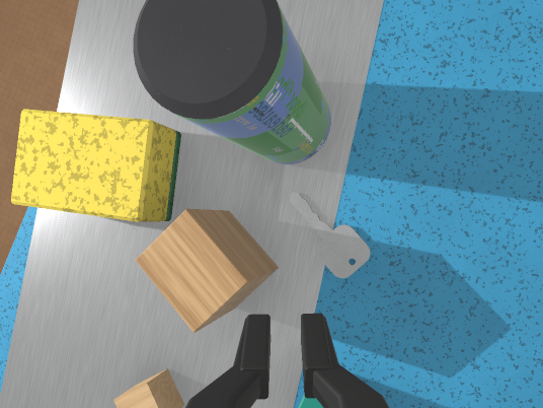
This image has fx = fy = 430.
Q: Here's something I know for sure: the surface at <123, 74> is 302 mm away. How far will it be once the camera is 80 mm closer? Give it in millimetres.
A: 222 mm.
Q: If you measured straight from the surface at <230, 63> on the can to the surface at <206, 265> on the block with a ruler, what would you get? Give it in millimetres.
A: 110 mm.
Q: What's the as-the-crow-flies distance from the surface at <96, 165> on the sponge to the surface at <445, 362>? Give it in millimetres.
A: 233 mm.
